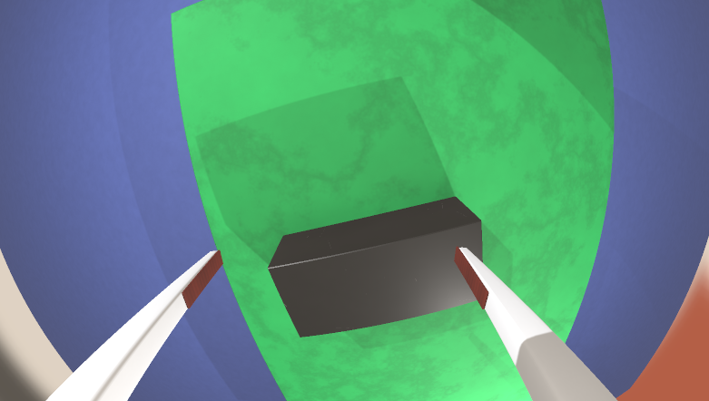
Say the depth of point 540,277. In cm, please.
About 34.4cm from the camera.
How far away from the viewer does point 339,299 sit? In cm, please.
Depth: 25.8cm.
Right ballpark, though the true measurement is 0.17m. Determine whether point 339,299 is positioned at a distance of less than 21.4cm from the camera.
Yes
